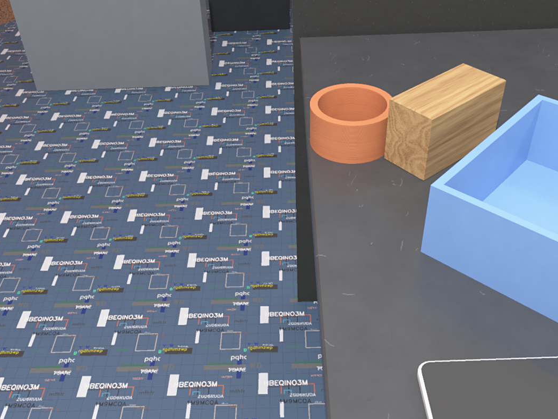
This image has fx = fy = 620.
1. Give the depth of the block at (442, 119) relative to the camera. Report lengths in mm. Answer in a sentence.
Along the camera's viewing axis, the block at (442, 119) is 616 mm out.
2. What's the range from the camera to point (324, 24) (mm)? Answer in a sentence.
The depth of point (324, 24) is 957 mm.
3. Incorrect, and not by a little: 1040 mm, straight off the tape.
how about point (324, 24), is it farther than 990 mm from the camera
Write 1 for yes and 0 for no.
1
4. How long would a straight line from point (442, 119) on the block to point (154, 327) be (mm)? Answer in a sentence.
The direct distance between point (442, 119) on the block and point (154, 327) works out to 948 mm.
